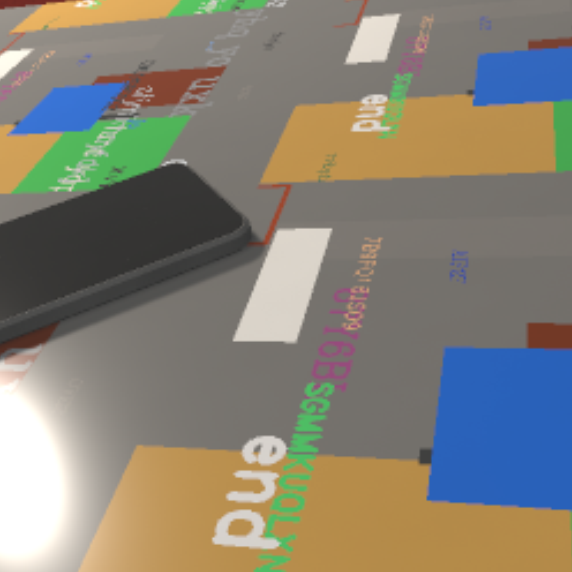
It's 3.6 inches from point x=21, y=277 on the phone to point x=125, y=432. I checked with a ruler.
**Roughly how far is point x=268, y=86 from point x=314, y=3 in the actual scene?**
Straight line: 4.8 inches.

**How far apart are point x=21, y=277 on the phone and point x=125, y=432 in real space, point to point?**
I get 3.6 inches.

